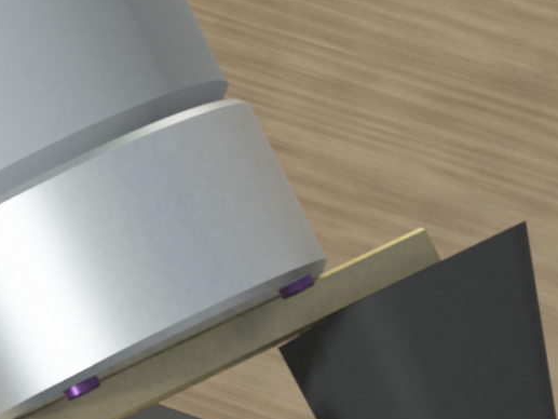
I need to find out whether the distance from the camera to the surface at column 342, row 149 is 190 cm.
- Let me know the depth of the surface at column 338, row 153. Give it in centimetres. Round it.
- 207 cm from the camera.
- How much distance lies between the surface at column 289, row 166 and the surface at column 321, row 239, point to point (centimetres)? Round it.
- Roughly 7 cm in a straight line.
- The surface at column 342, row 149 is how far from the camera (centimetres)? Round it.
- 208 cm or so.
